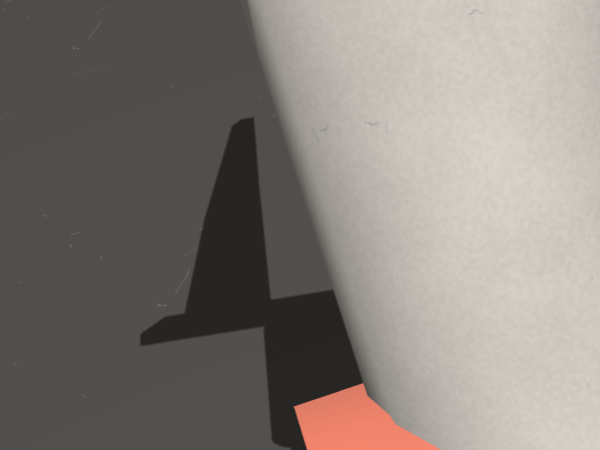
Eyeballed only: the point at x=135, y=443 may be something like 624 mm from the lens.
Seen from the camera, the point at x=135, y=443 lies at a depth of 581 mm.
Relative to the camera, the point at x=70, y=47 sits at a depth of 762 mm.
